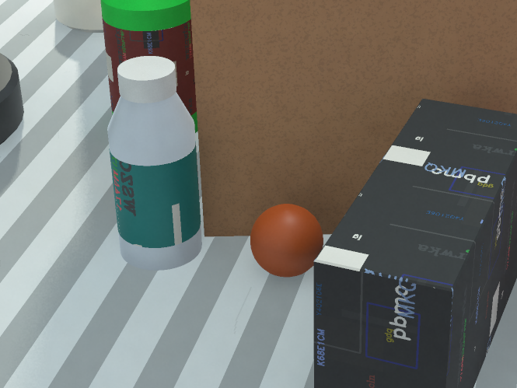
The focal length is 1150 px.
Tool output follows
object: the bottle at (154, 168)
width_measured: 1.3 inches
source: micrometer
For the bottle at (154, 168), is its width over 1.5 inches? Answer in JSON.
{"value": false}
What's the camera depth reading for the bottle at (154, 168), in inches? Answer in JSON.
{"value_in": 17.5}
